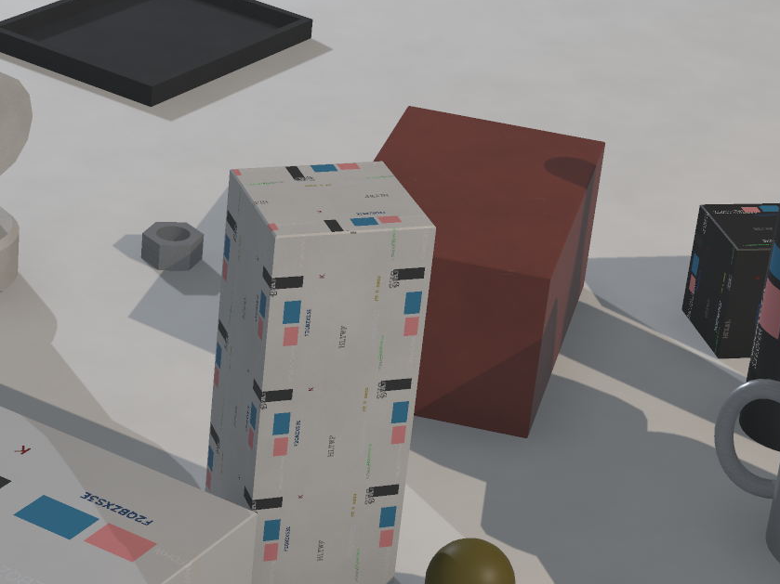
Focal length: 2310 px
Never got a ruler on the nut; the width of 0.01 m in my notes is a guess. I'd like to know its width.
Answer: ~0.04 m
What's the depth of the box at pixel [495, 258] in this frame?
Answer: ~1.23 m
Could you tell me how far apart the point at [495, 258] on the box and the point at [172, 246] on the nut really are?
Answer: ~0.25 m
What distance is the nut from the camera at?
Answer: ~1.38 m
